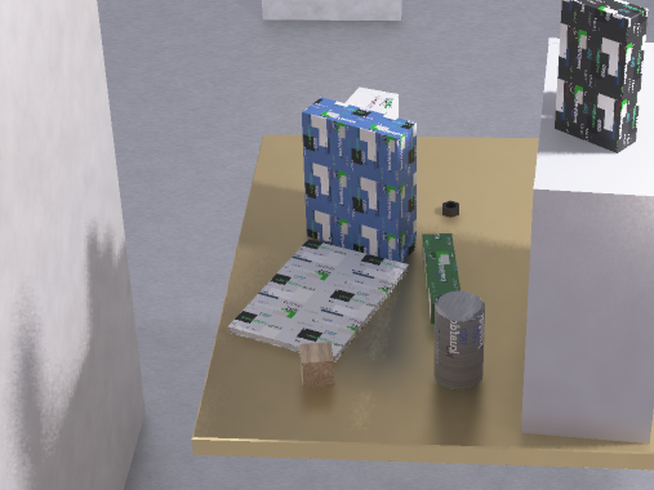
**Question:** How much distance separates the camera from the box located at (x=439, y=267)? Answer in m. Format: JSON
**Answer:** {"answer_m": 2.26}

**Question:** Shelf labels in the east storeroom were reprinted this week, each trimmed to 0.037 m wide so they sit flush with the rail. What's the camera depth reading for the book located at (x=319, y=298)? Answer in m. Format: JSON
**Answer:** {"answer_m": 2.24}

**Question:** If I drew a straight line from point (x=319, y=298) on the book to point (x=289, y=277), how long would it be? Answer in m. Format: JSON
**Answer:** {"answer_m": 0.07}

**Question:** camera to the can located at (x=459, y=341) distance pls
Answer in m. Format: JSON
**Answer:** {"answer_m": 2.03}

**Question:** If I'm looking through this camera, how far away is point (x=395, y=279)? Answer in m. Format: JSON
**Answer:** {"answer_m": 2.28}

